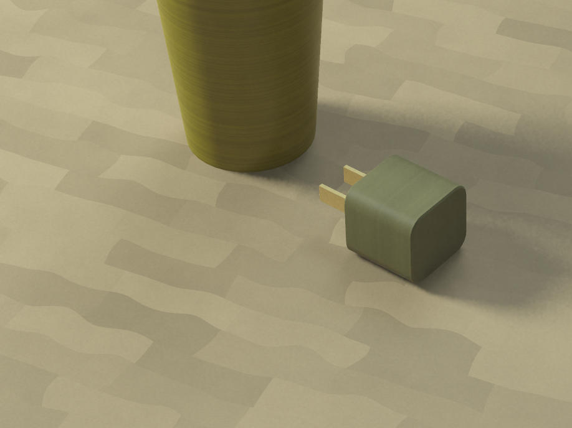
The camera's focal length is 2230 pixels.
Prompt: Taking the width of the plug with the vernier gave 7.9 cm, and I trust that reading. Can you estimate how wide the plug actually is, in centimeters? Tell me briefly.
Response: 7.9 cm wide.

